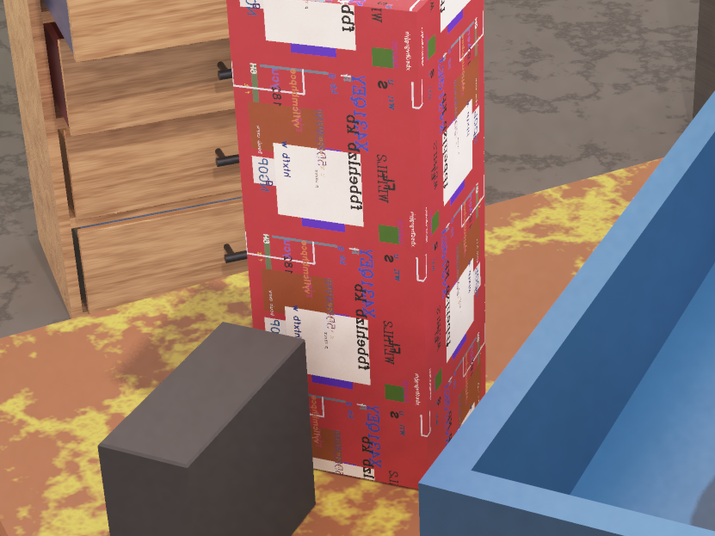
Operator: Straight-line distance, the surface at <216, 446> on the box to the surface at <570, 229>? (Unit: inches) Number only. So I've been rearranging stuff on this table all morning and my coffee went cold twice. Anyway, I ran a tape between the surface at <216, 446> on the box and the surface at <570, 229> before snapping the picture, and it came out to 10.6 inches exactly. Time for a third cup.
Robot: 10.6
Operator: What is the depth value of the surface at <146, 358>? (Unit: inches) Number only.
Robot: 24.8
